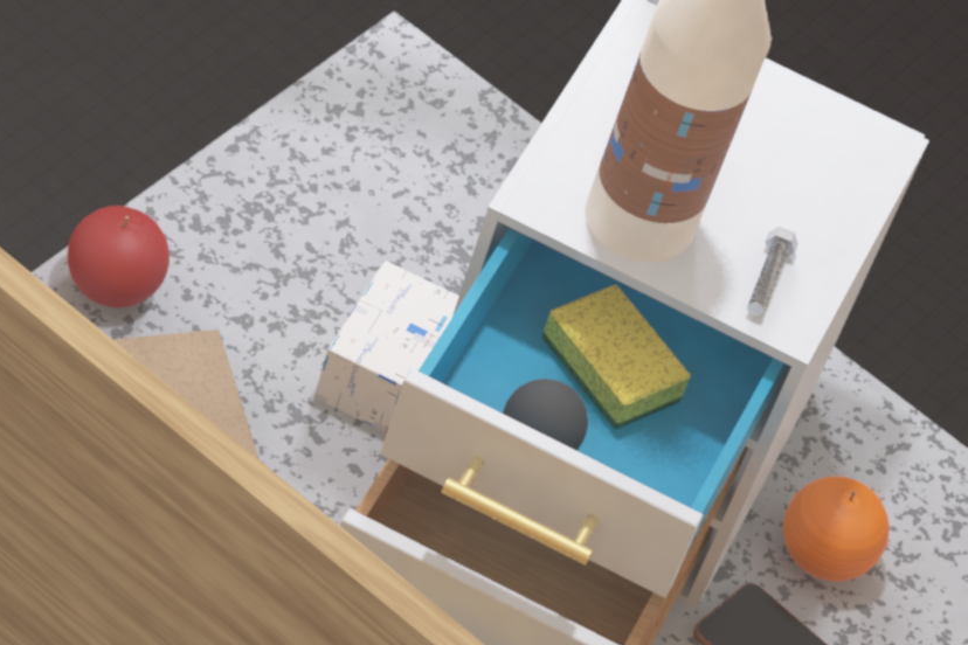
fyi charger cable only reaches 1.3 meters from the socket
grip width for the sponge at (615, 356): 0.06 meters
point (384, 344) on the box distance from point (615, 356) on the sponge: 0.25 meters
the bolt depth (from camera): 2.45 meters
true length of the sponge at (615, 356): 0.09 meters
